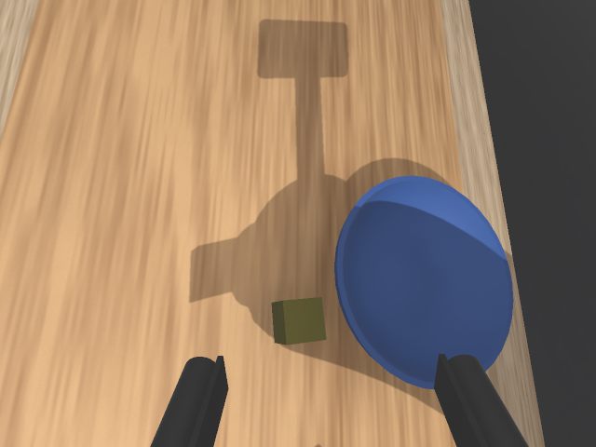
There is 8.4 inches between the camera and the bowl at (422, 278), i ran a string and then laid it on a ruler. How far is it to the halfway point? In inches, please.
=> 4.2 inches
